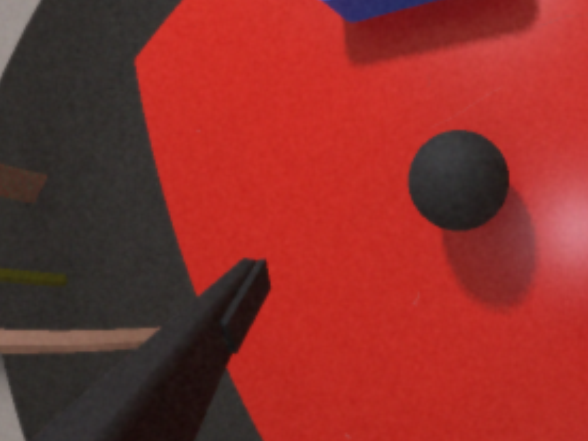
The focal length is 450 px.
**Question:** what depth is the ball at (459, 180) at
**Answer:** 16.7 cm

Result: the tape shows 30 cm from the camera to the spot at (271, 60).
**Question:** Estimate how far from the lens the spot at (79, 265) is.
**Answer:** 243.3 cm

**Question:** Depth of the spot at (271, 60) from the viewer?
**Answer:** 30 cm

